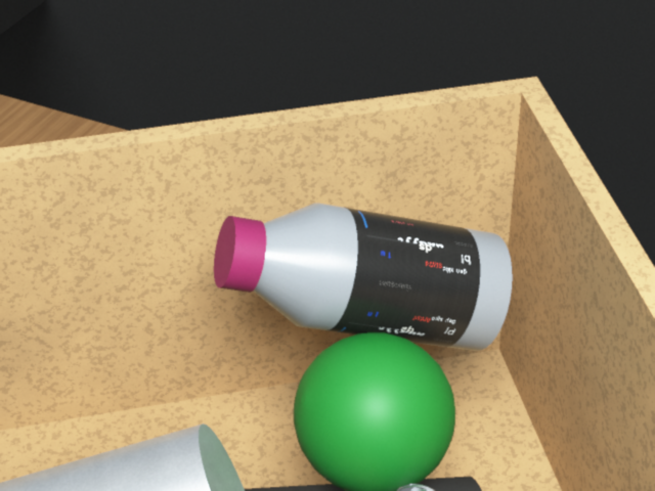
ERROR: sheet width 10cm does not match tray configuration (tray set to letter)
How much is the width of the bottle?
5.1cm
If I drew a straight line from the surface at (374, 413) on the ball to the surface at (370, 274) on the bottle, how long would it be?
5.8cm
